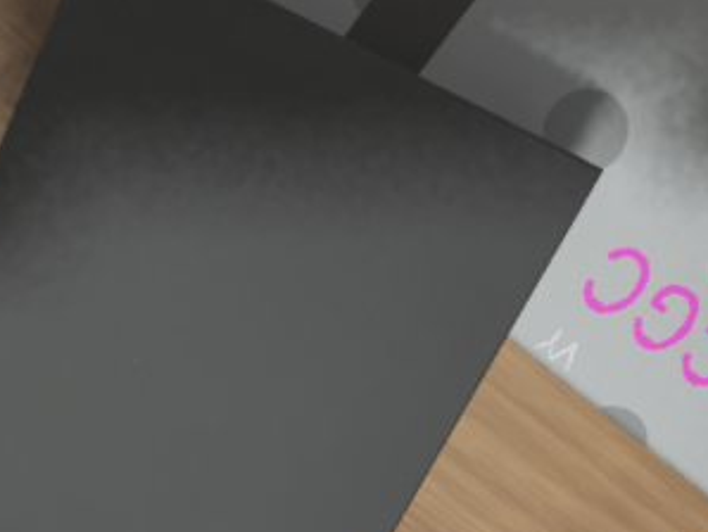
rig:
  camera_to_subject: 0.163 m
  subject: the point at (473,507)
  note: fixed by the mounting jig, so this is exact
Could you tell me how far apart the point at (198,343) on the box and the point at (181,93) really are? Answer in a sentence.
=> It comes to 0.031 m.
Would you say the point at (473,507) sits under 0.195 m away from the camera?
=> yes
